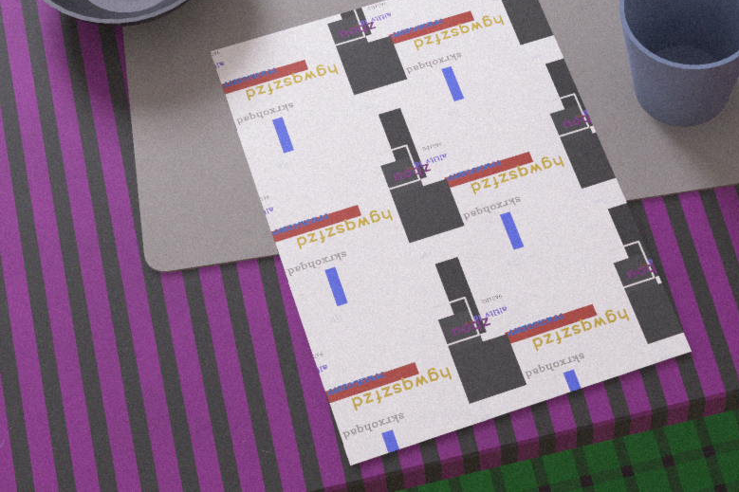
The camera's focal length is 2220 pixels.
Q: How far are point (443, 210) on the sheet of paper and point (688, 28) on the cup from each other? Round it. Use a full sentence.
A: A straight line from point (443, 210) on the sheet of paper to point (688, 28) on the cup would be 0.2 meters long.
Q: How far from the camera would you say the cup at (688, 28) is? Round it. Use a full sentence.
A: The camera depth at the cup at (688, 28) is 1.4 meters.
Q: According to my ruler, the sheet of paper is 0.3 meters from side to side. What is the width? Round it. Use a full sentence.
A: The width across the sheet of paper works out to 0.3 meters.
